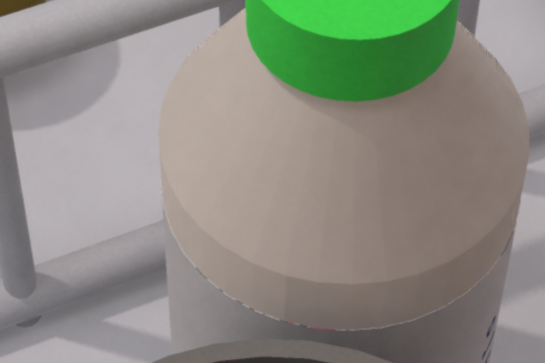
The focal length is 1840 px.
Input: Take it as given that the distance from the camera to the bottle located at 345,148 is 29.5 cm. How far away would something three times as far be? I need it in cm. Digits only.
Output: 88.5
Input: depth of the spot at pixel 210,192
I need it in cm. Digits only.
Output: 30.8
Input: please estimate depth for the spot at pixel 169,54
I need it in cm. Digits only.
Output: 46.3
